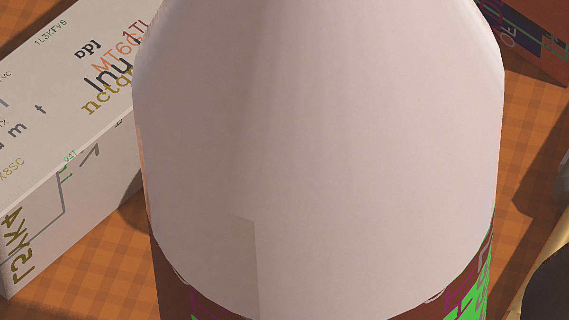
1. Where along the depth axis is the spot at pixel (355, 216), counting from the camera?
42 centimeters
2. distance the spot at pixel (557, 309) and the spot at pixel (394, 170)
11 centimeters
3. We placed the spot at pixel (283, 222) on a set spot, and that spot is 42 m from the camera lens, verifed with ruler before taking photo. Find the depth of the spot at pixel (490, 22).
69 centimeters
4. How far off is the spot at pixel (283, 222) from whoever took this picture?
About 42 centimeters, going by the photo. Is 42 m a typo?
